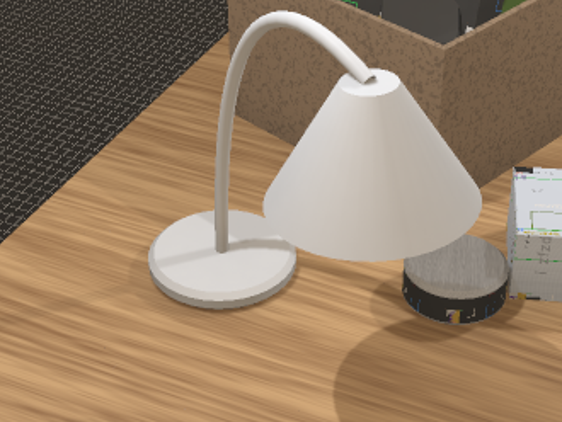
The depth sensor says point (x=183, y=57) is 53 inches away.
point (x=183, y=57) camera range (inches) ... 53
